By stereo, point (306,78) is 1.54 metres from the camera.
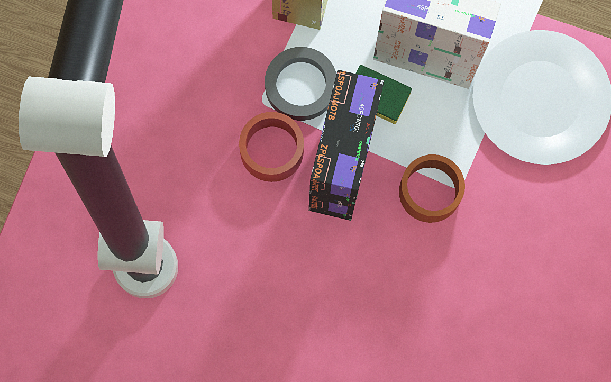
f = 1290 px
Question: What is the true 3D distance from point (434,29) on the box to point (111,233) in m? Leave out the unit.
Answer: 0.42

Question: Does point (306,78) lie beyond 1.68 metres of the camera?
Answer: no

